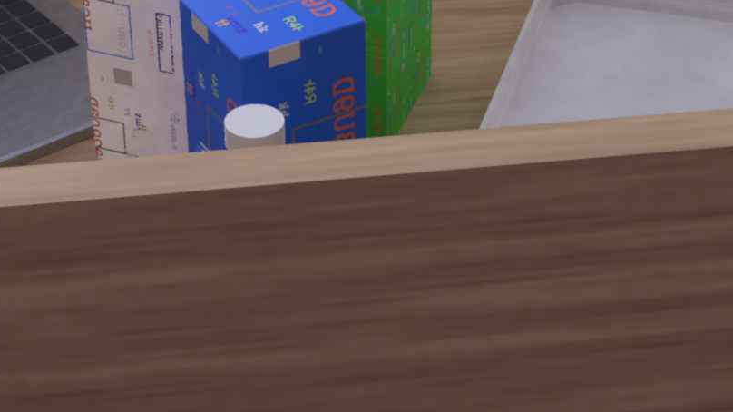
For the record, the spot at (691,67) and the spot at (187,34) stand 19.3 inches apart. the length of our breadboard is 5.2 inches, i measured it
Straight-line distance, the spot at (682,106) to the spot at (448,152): 37.8 inches.
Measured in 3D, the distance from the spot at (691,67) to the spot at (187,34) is 19.3 inches.
